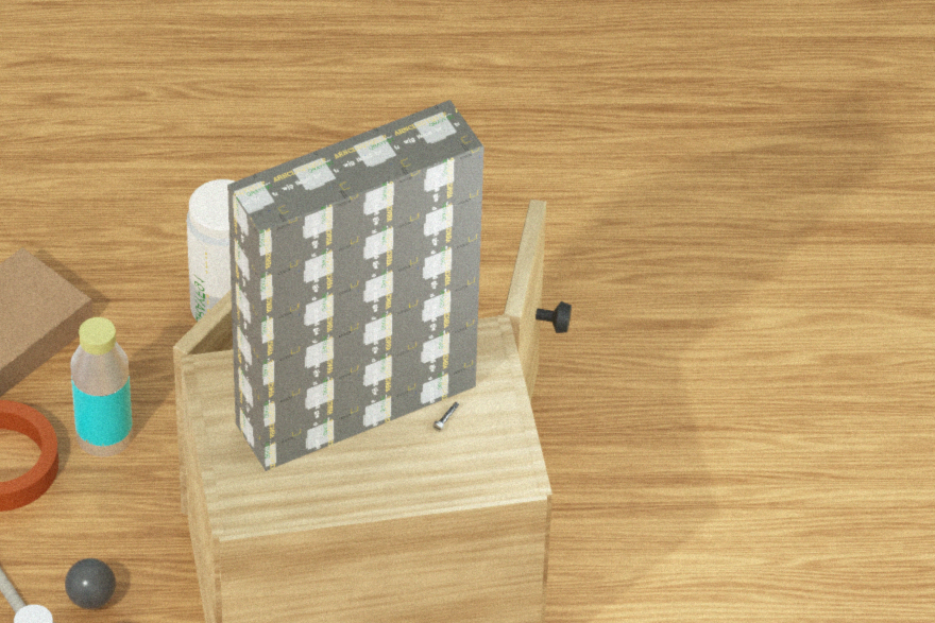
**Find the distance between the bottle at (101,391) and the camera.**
3.68 metres

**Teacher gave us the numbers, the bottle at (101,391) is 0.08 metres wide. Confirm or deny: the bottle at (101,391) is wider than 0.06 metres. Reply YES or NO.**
YES

